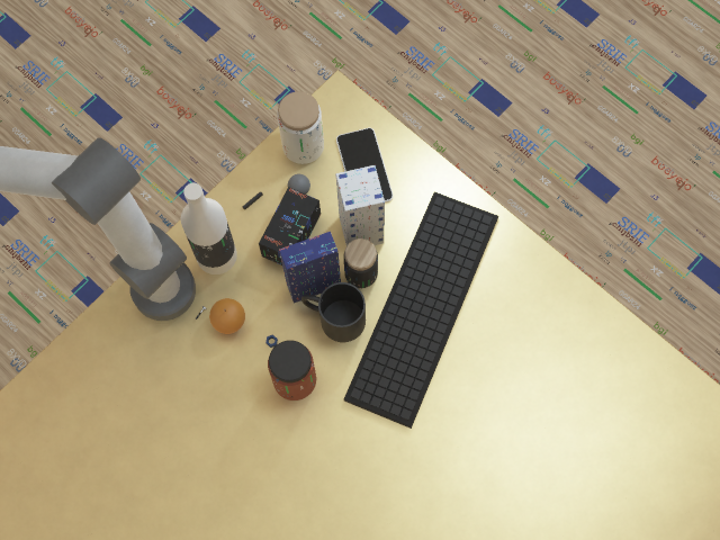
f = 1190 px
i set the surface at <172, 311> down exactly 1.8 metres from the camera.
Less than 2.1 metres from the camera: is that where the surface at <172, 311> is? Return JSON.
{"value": true}
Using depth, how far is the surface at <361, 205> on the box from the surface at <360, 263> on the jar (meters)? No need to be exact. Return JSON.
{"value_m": 0.1}
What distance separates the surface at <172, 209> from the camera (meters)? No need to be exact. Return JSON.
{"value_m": 2.5}
